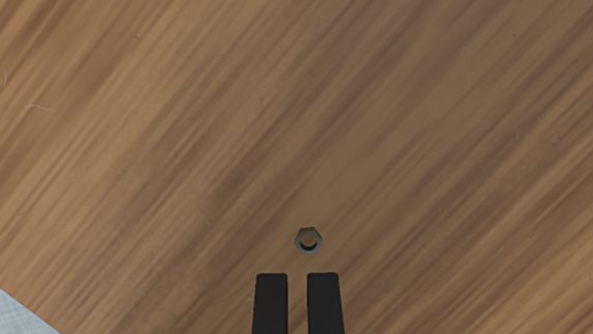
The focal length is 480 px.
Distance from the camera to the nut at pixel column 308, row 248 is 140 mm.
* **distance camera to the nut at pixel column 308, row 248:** 140 mm
